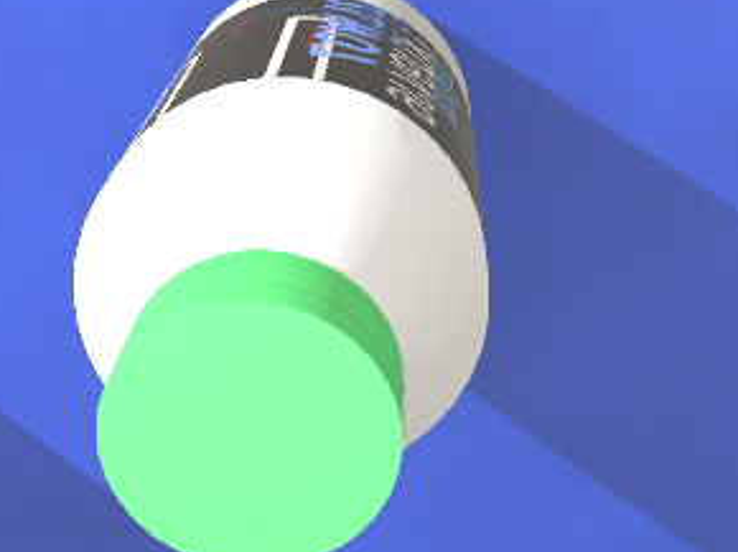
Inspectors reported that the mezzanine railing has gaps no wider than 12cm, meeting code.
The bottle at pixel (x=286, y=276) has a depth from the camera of 14cm.
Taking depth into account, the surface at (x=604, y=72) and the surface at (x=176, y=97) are 9cm apart.
